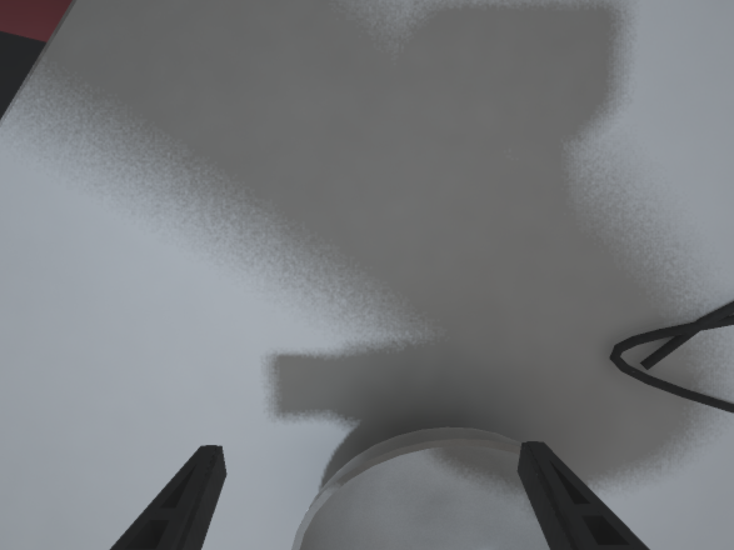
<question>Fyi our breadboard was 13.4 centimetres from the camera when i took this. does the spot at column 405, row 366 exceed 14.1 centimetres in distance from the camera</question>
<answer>yep</answer>
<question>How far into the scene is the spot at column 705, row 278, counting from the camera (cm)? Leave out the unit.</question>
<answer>17.6</answer>
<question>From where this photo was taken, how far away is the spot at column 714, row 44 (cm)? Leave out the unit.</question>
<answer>14.8</answer>
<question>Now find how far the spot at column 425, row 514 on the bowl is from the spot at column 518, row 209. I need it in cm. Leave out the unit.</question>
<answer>14</answer>
